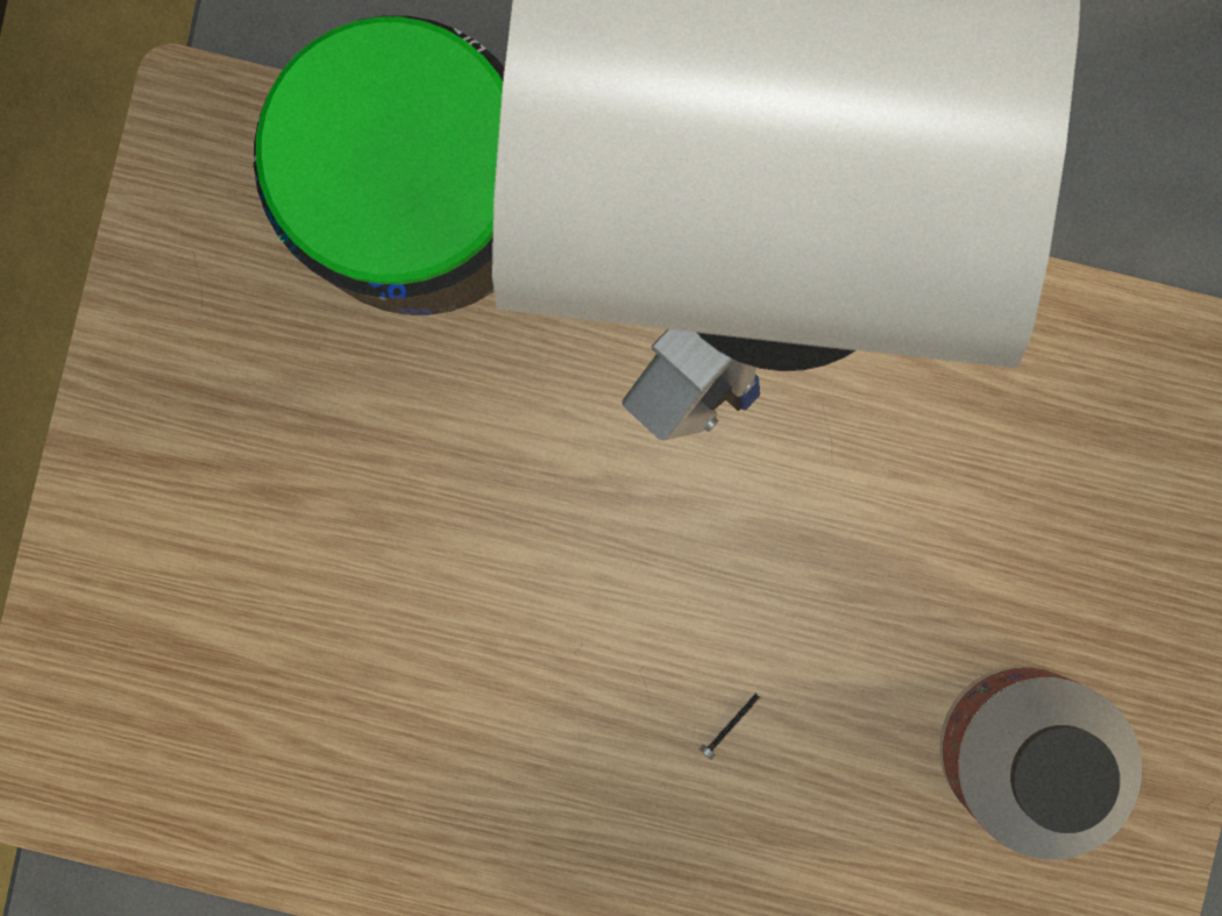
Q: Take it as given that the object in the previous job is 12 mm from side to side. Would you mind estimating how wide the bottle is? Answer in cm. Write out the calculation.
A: Distance from the camera ≈ 91.6 cm
Edges: (978, 822), (1104, 696)
Size in pixels = √((1104 − 978)² + (822 − 696)²) = 178 px
Focal length ≈ 3110 px
Physical size = distance from the camera × size in pixels ÷ focal length = 91.6 × 178 ÷ 3110 = 5.2 cm
